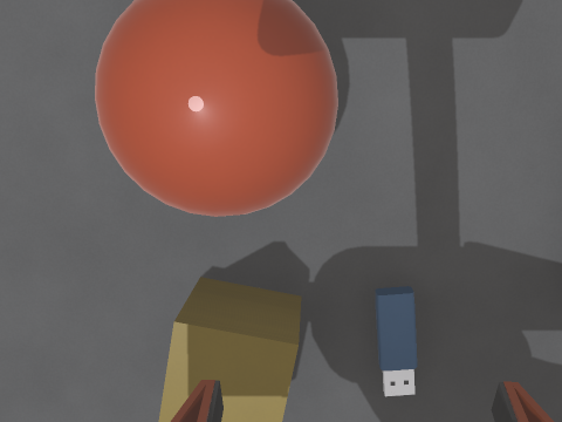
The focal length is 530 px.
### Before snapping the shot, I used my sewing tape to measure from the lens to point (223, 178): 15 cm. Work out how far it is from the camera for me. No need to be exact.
15 cm.

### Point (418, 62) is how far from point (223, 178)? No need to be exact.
10 cm.

